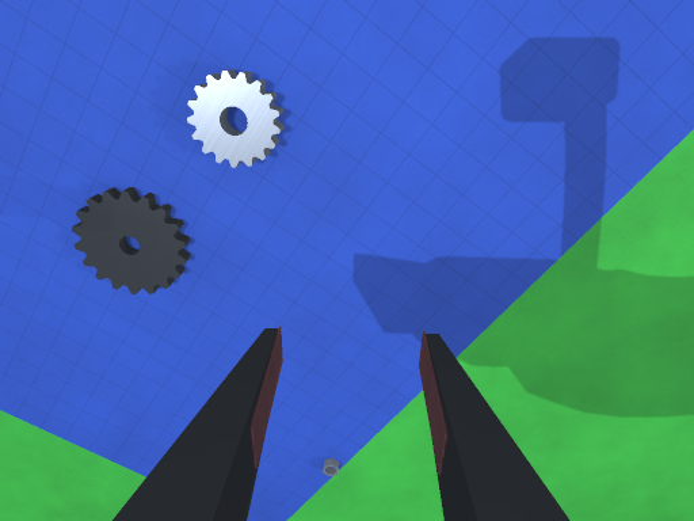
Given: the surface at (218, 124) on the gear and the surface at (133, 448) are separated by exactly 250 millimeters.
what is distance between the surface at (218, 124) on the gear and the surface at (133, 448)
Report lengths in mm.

I get 250 millimeters.

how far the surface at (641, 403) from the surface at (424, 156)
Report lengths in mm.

I get 224 millimeters.

